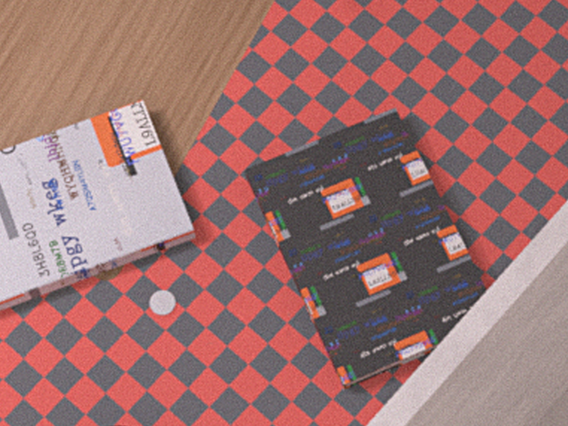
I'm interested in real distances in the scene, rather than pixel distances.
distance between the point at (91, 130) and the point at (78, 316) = 0.6 ft
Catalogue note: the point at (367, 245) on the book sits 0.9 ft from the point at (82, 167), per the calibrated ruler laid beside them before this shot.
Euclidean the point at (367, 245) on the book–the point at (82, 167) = 0.9 ft
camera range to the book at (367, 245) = 4.9 ft
